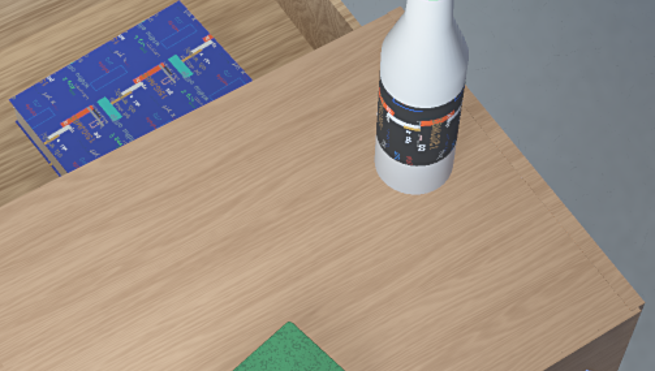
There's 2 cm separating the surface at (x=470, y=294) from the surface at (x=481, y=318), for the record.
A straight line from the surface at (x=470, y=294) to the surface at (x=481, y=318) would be 2 cm long.
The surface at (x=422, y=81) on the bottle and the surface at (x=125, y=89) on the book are 38.5 cm apart.
